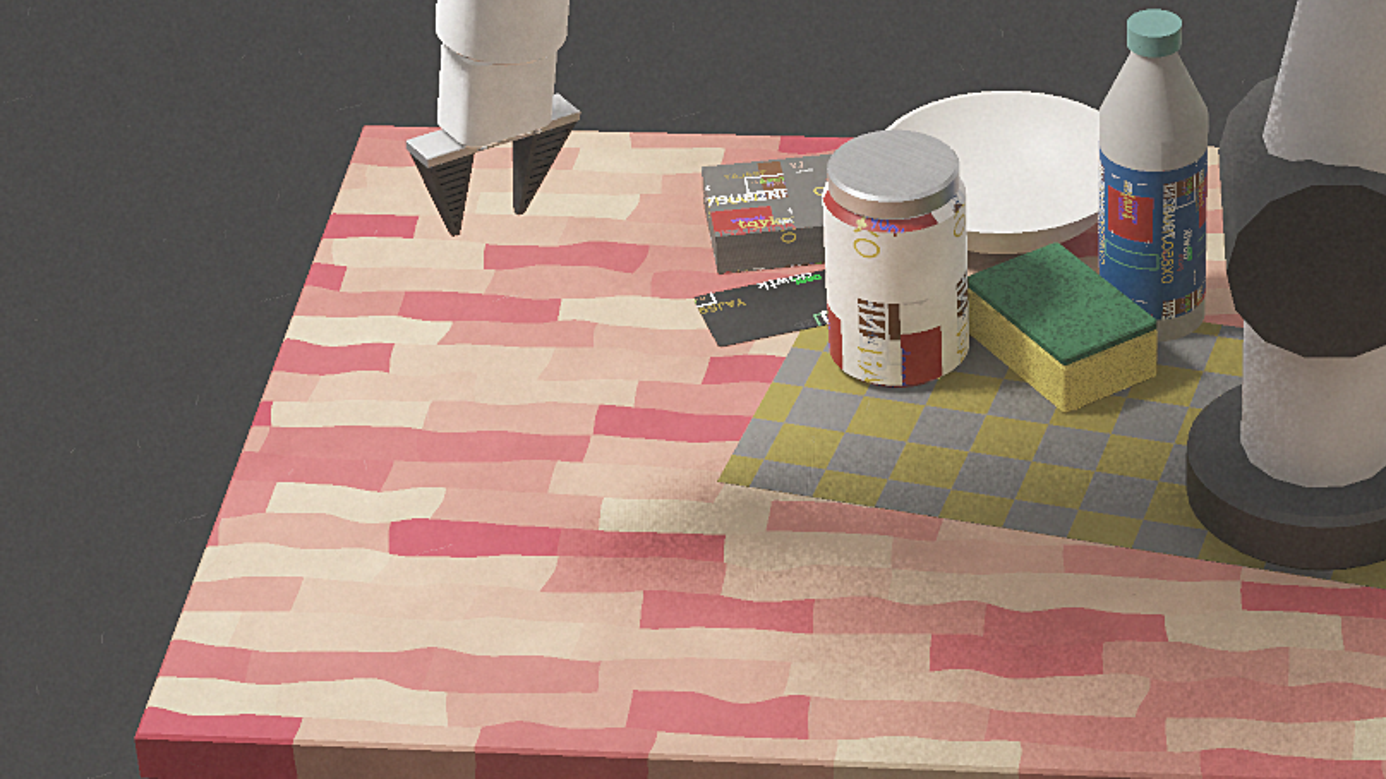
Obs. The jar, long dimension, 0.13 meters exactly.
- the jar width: 0.07 meters
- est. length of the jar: 0.13 meters
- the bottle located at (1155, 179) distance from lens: 2.09 meters
